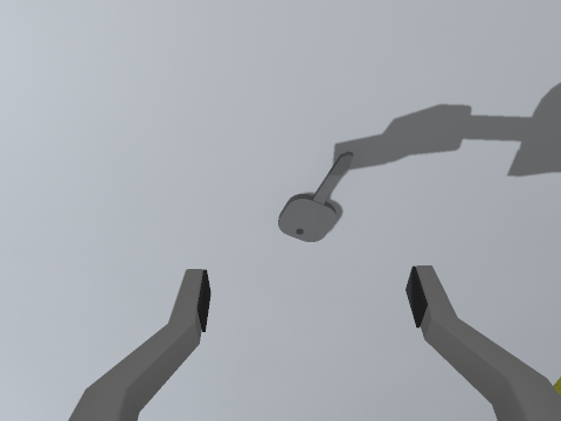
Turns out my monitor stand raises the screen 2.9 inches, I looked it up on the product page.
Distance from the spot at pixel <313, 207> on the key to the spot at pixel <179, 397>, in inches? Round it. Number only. 9
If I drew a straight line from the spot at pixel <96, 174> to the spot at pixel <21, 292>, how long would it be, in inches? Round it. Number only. 4
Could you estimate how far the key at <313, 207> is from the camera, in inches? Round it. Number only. 8
